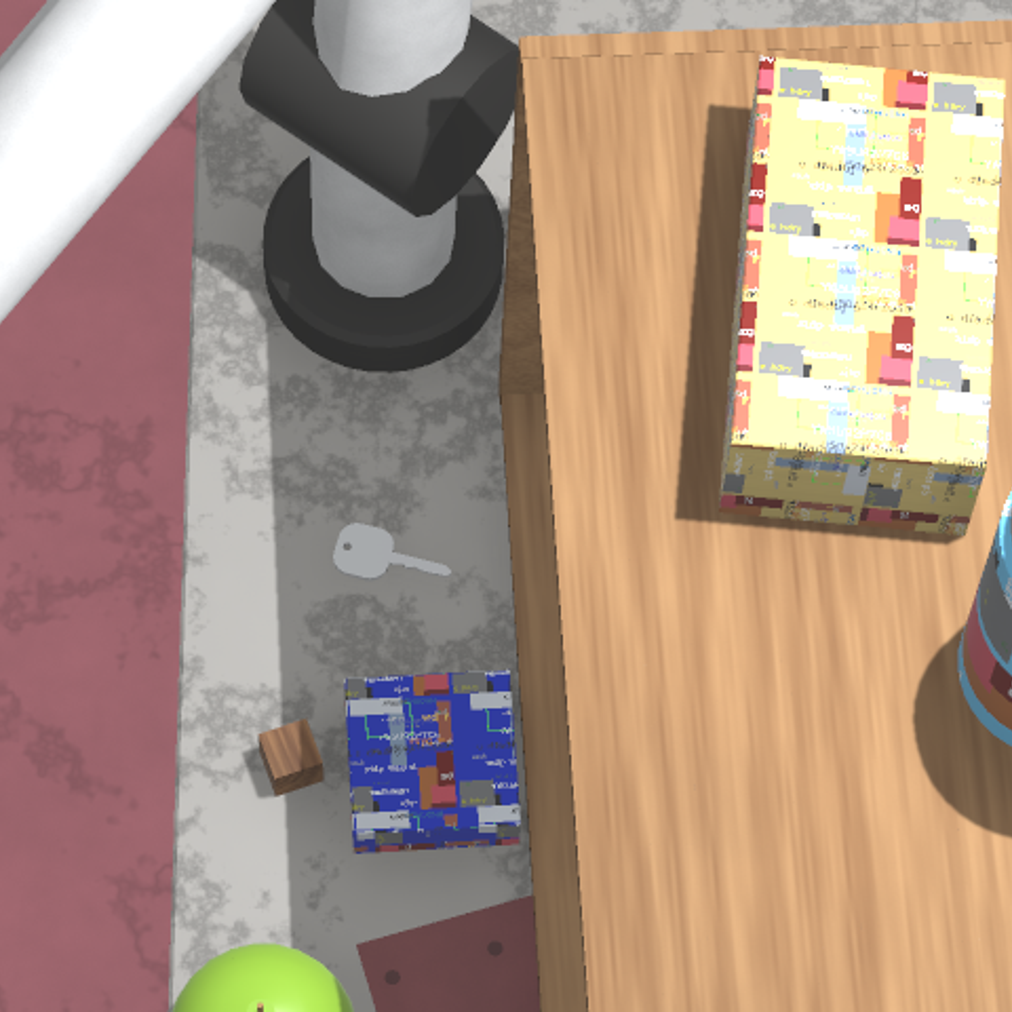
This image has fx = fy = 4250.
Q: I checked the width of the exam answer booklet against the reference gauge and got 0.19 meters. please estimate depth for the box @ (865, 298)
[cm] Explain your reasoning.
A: True size: about 9.9 cm
Endpoints: (735, 286), (994, 305)
Apparent size = sqrt((994 - 735)^2 + (305 - 286)^2) = 260 px
Depth = focal length * true size / apparent size = 4250 * 9.9 / 260 = 161.8 cm
